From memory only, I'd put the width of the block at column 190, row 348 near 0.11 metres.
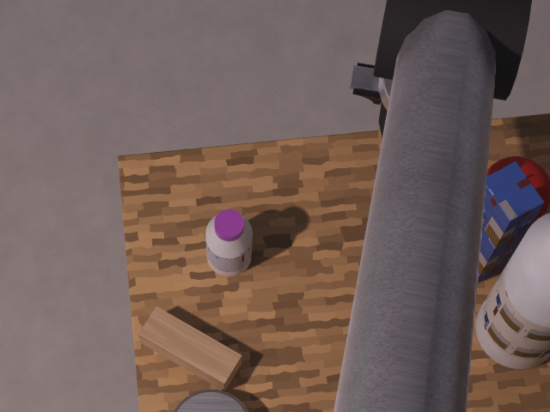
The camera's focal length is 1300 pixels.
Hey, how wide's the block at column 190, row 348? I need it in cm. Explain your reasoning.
Distance ≈ 132.3 cm
Edge pixels: (180, 365), (199, 331)
Span in the image = √((199 − 180)² + (365 − 331)²) = 39 px
True span = distance × span in the image / focal length = 132.3 × 39 / 1300 = 4.0 cm
